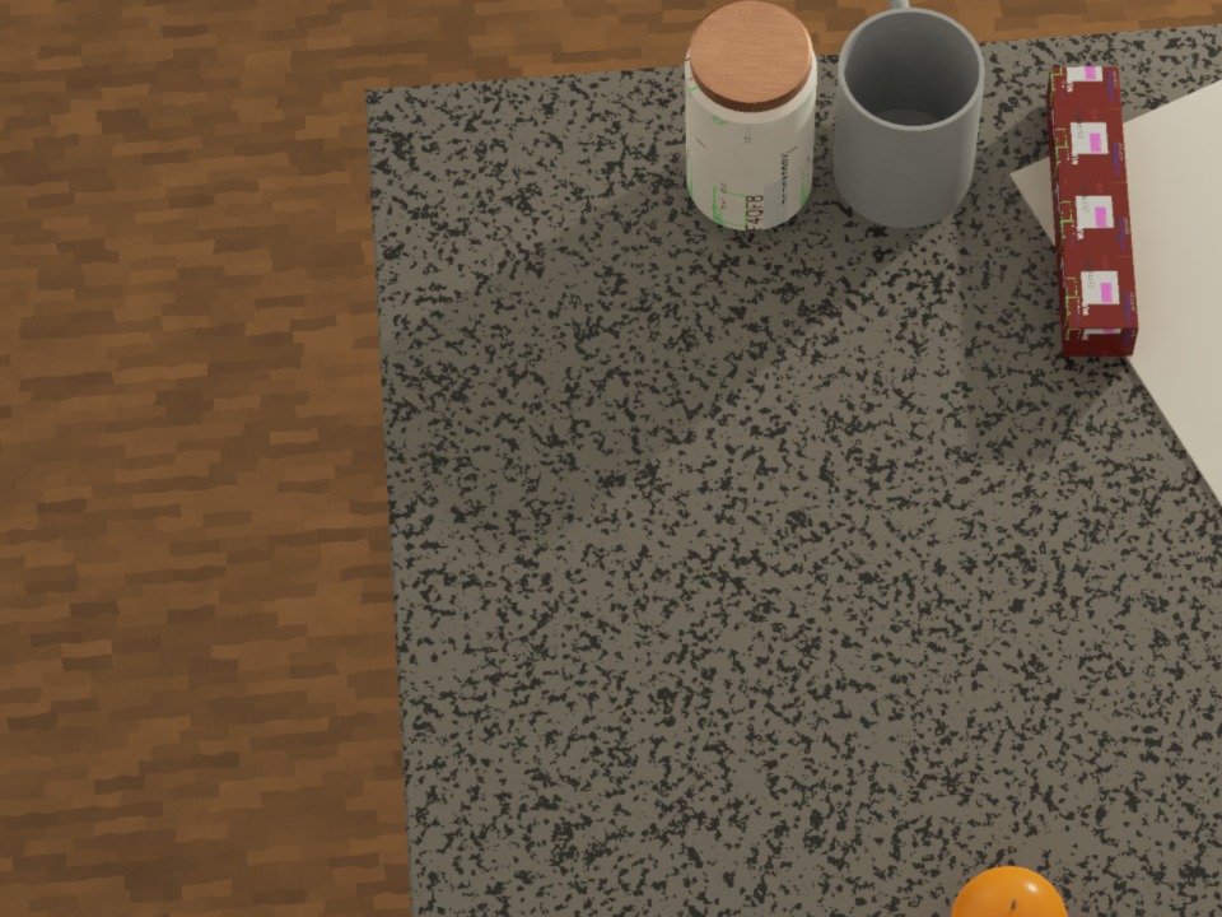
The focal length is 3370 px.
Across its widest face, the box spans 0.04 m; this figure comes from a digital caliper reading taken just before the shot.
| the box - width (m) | 0.04 |
